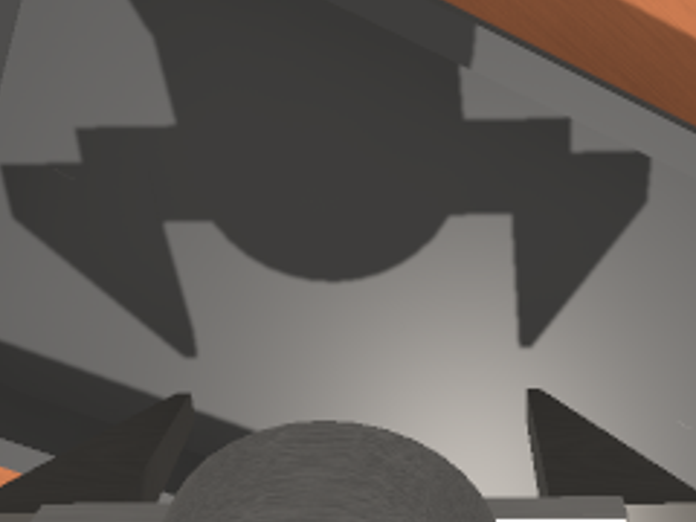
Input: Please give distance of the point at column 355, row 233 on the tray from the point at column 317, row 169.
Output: roughly 1.7 cm
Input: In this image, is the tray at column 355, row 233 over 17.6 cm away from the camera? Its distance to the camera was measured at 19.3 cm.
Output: yep
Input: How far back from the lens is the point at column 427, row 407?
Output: roughly 21 cm
